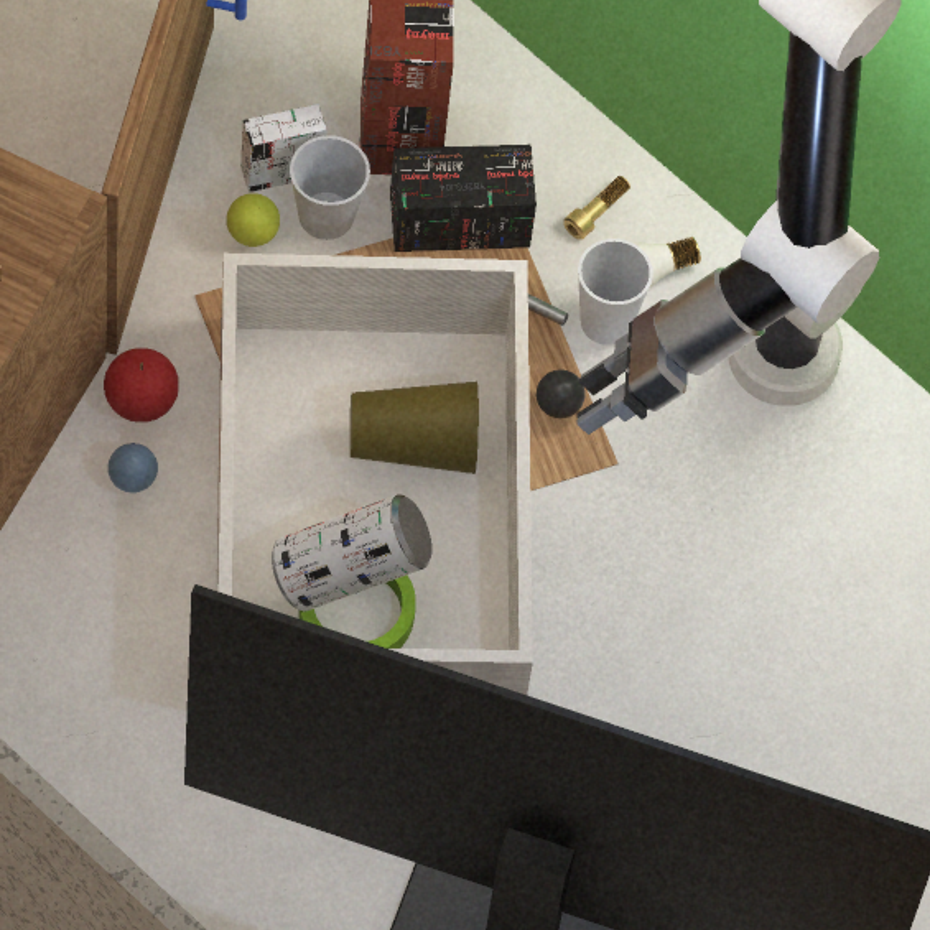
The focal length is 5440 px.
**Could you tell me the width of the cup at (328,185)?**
0.07 meters

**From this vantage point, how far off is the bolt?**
4.83 meters

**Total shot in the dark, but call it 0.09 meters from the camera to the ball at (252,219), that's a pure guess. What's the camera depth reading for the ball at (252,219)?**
4.76 meters

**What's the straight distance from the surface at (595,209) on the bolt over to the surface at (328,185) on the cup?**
0.24 meters

